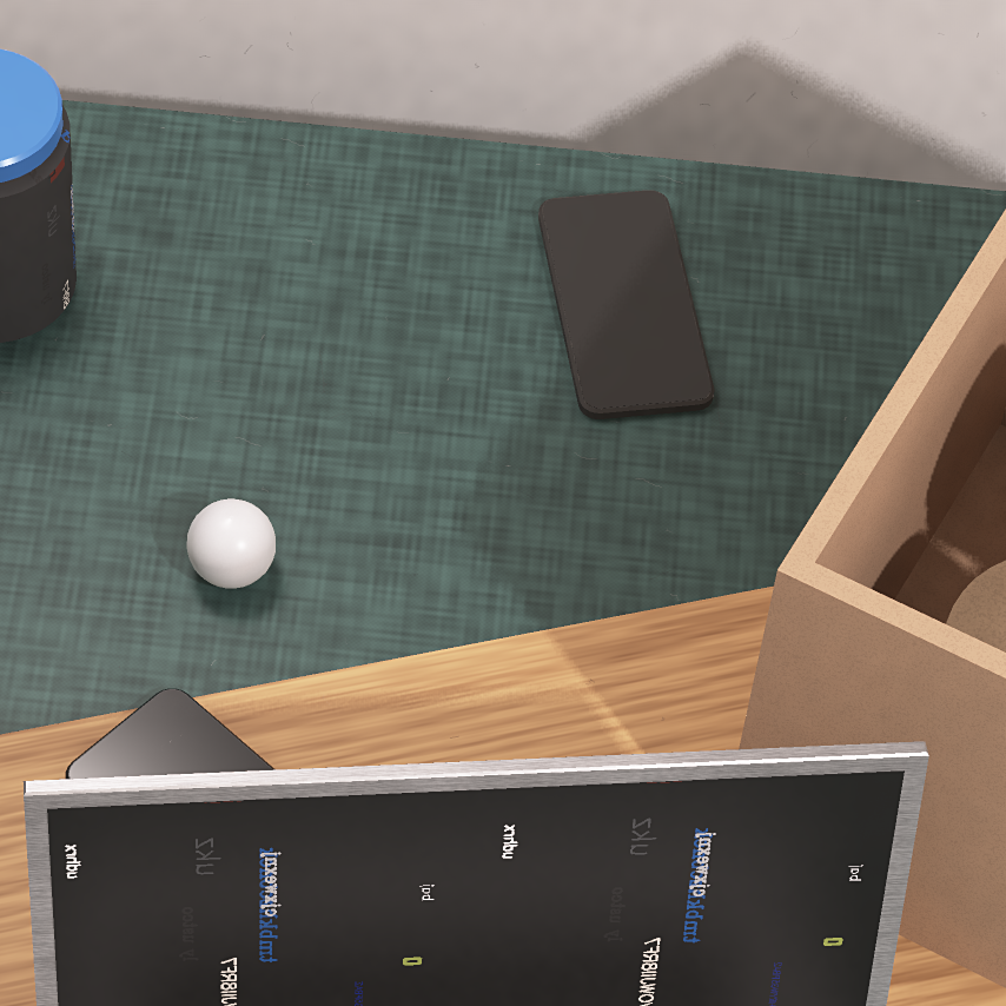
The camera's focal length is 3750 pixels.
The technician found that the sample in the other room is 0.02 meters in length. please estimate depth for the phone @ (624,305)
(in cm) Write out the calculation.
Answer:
True size ≈ 6.9 cm
Edge pixels: (559, 318), (689, 290)
Apparent size = √((689 - 559)² + (318 - 290)²) = 133 px
Distance = focal length · true size / apparent size = 3750 · 6.9 / 133 = 194.5 cm
